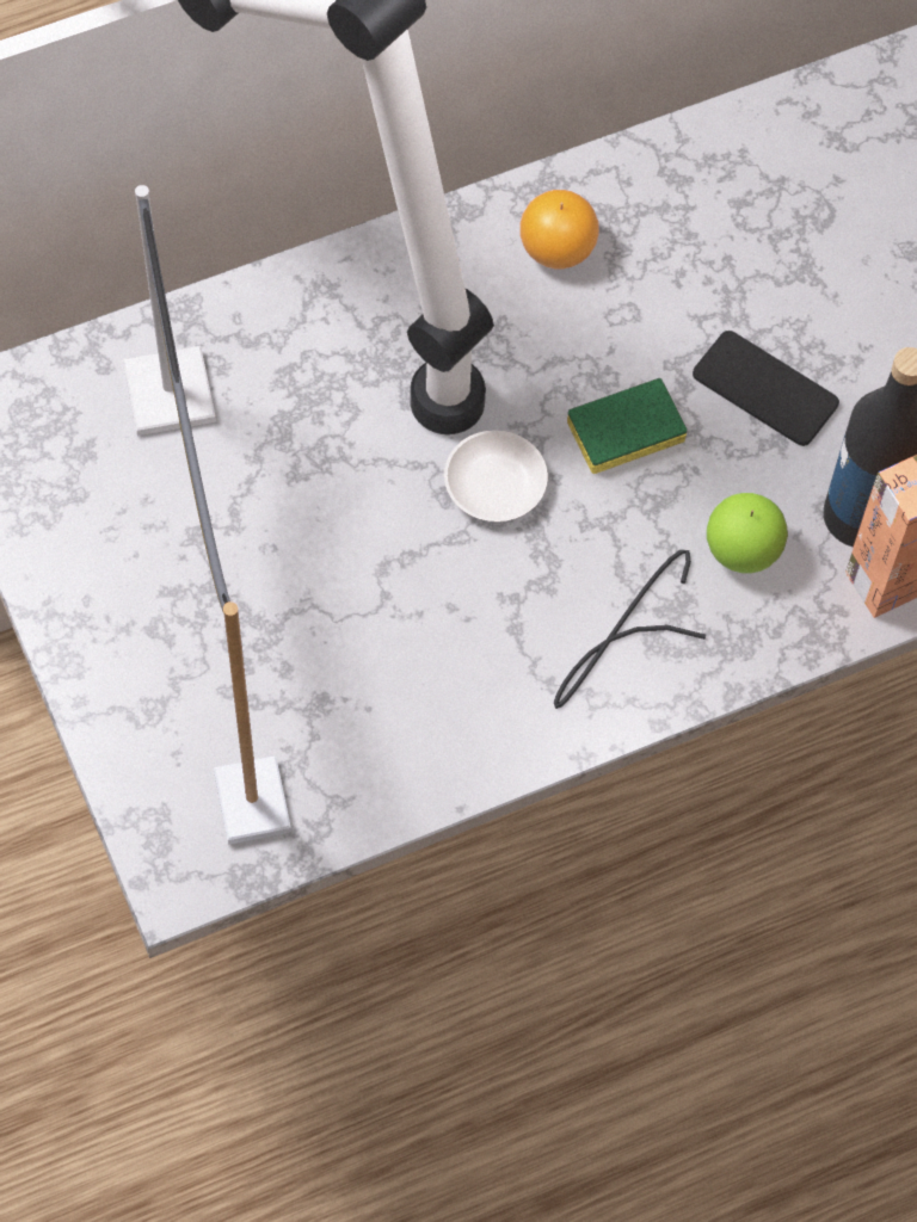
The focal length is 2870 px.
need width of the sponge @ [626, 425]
Approximately 0.07 m
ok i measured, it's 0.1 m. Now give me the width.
0.1 m
